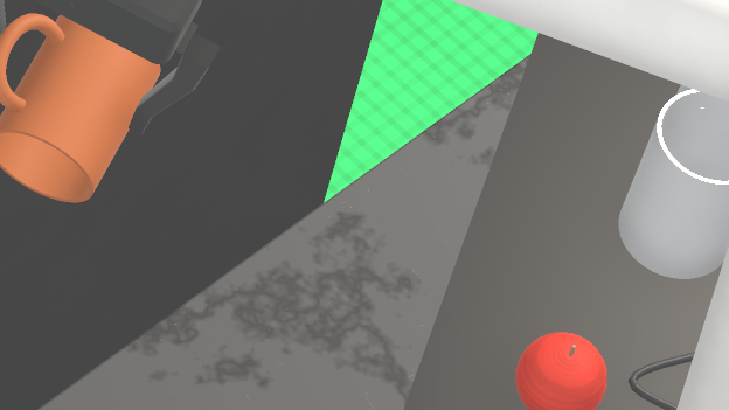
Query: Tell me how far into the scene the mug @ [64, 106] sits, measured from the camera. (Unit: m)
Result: 2.27 metres
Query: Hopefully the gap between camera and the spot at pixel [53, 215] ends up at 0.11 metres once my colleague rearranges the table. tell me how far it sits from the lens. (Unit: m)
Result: 3.02 metres
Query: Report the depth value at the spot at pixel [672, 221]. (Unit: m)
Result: 2.52 metres
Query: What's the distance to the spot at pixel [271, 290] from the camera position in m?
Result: 2.51 metres
